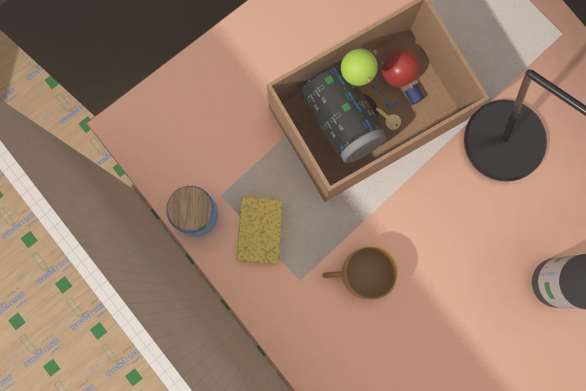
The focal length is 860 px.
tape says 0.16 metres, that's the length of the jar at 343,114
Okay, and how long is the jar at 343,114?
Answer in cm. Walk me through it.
Actual size ~ 16.0 cm (your figure)
No estimate is needed, so the answer is 16.0 cm.
